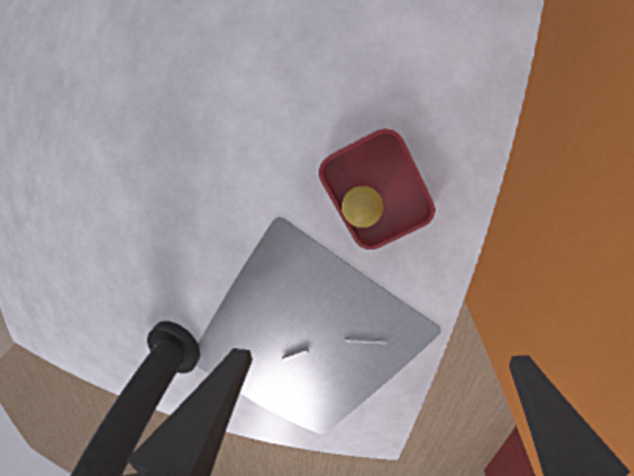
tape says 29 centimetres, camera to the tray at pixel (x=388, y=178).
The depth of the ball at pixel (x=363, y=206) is 27 centimetres.
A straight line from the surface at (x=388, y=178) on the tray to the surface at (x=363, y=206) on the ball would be 4 centimetres long.
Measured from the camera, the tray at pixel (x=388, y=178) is 29 centimetres away.
